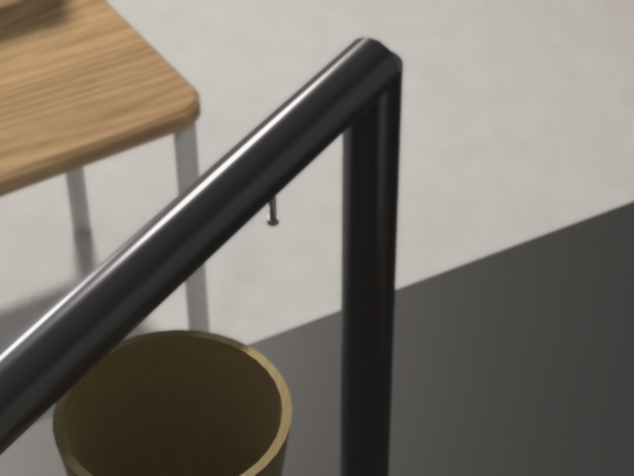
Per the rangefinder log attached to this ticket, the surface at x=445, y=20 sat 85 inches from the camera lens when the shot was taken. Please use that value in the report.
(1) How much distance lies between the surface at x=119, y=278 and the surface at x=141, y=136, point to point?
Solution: 40.4 inches
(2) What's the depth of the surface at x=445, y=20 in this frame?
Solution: That's 85 inches.
